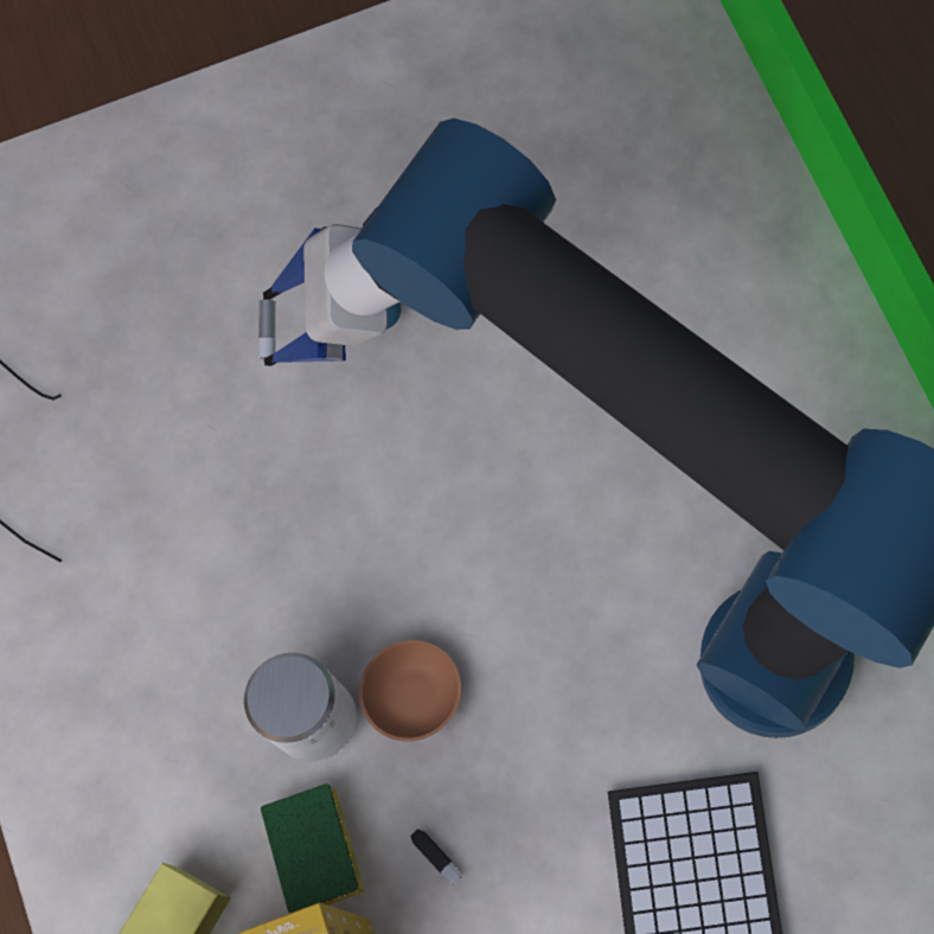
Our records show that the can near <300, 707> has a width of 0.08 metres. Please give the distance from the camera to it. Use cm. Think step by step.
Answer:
Real size ~ 8.0 cm (your figure)
Opposite edges: (268, 739), (332, 675)
Size in pixels = sqrt((332 - 268)**2 + (739 - 675)**2) = 91 px
Focal length ~ 1620 px
Distance = focal length * real size / size in pixels = 1620 * 8.0 / 91 = 142.4 cm
